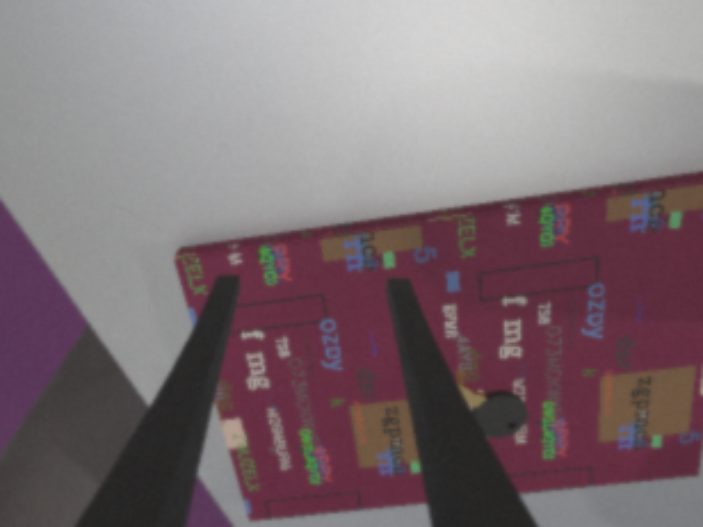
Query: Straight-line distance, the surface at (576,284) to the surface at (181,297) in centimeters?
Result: about 16 cm
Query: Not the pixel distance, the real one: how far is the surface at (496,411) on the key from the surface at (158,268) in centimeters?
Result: about 15.6 cm
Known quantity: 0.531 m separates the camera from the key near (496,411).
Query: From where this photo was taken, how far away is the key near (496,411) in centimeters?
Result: 53.1 cm
